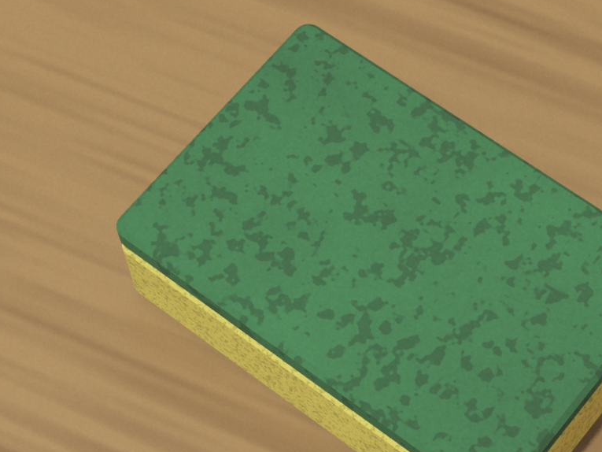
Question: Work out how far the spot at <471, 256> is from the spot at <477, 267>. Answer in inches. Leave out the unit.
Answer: 0.1

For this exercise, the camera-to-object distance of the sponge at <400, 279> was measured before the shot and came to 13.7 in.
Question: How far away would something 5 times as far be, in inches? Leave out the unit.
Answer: 68.5

